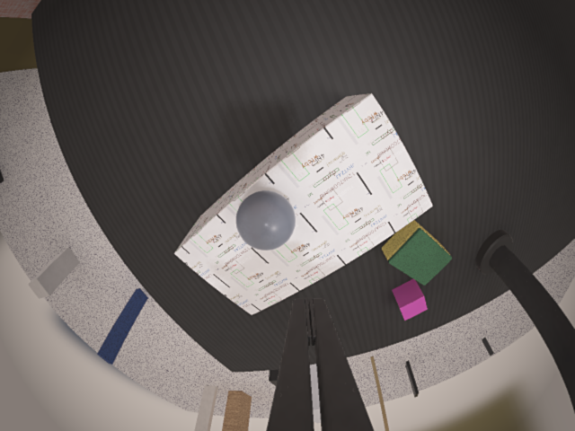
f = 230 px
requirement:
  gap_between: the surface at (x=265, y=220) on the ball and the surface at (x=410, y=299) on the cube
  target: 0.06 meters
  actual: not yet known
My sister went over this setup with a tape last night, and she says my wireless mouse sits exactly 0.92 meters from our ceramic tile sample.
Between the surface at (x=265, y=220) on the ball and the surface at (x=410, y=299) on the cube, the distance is 0.29 meters.
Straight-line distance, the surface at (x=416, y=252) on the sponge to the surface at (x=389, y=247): 0.04 meters.
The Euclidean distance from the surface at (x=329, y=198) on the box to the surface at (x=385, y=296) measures 0.26 meters.
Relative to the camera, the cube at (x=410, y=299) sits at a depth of 0.3 meters.
